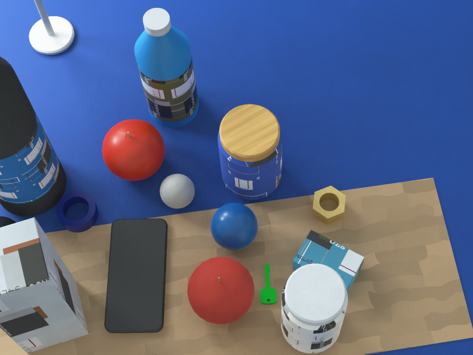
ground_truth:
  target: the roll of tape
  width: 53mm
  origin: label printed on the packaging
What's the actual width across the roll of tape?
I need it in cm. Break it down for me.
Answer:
Real size = 5.3 cm, as given
So the width is 5.3 cm.
